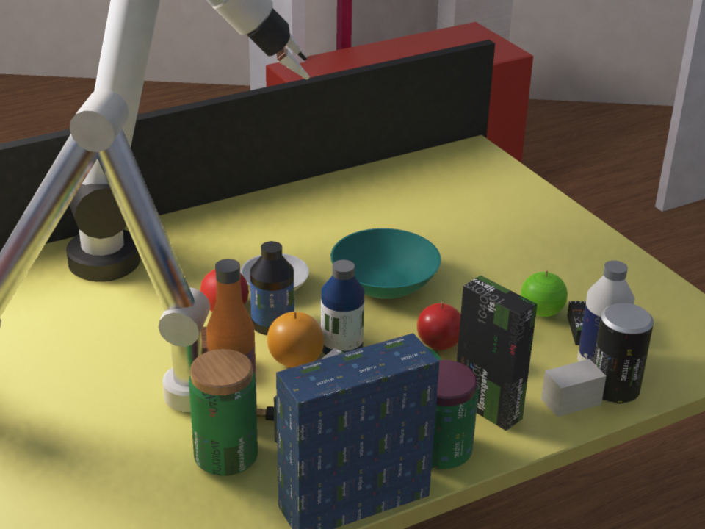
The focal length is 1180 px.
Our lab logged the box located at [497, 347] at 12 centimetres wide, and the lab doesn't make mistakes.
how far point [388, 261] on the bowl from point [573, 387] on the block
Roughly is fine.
52 centimetres
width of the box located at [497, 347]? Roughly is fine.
12 centimetres
